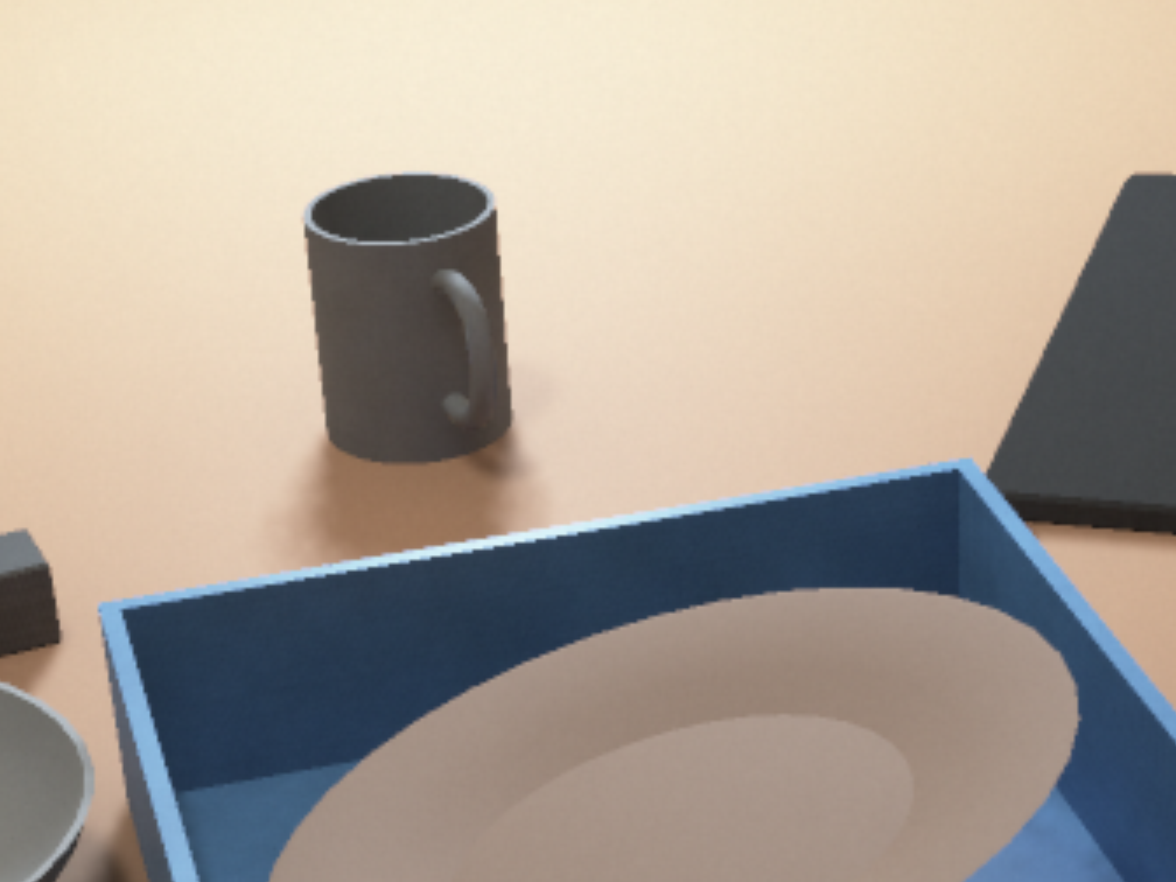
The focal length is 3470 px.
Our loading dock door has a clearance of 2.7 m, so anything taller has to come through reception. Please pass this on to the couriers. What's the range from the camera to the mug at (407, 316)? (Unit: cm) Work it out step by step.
Actual span ~ 12.0 cm
Edge pixels: (396, 173), (419, 459)
Span in the image = sqrt((419 - 396)**2 + (459 - 173)**2) = 287 px
Depth = focal length * actual span / span in the image = 3470 * 12.0 / 287 = 145.1 cm
